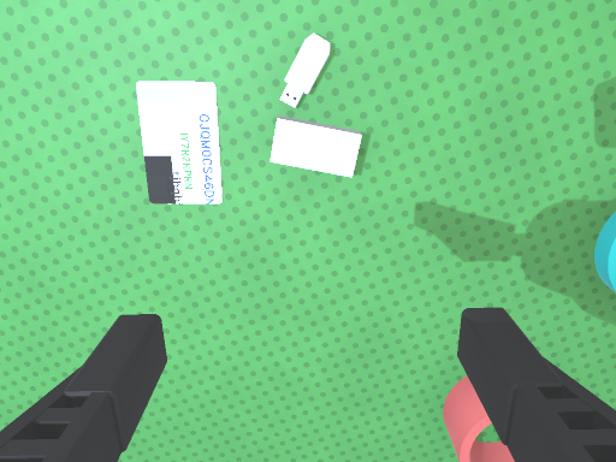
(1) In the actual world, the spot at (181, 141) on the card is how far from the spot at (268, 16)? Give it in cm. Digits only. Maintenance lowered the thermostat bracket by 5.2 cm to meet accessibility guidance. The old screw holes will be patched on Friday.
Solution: 10.3
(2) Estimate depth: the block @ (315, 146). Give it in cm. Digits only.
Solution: 30.6
